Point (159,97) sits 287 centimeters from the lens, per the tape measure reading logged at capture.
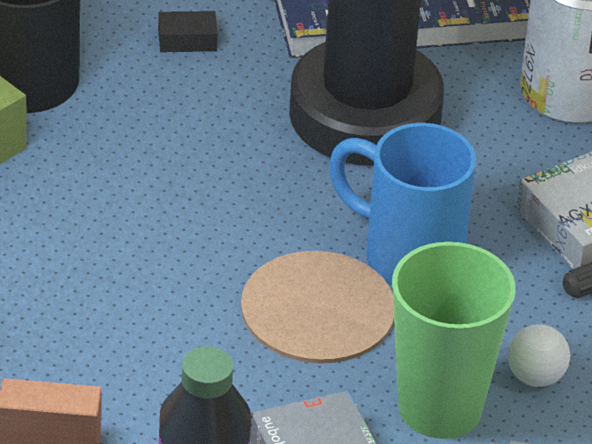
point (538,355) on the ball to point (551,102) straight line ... 32 centimeters
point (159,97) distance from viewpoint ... 287 centimeters
